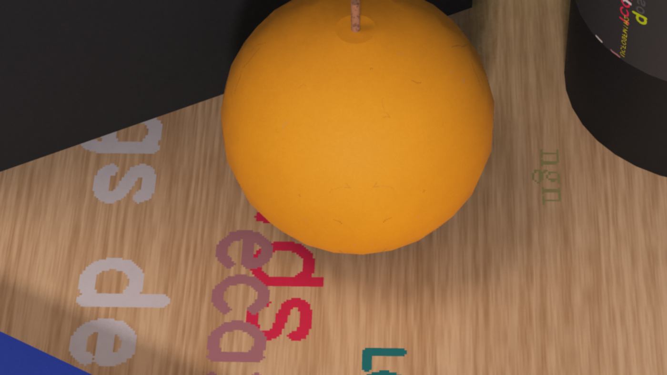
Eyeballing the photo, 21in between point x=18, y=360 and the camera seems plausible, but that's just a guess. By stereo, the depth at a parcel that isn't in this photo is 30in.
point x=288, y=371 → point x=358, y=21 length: 4in
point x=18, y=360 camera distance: 22in
